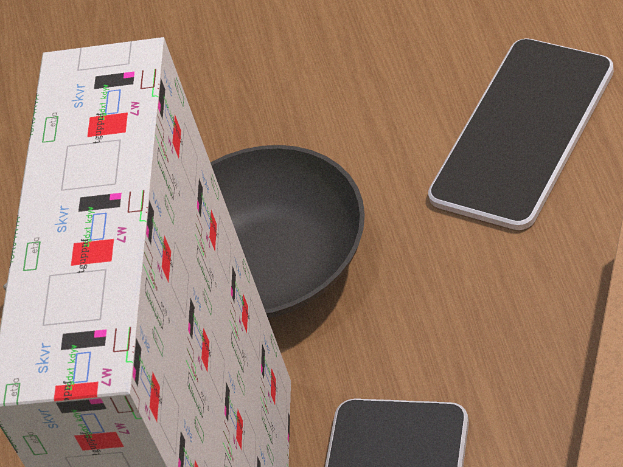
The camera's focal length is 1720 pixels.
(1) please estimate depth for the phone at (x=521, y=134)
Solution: About 1.086 meters
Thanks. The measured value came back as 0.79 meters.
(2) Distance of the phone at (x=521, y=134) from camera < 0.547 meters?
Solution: No
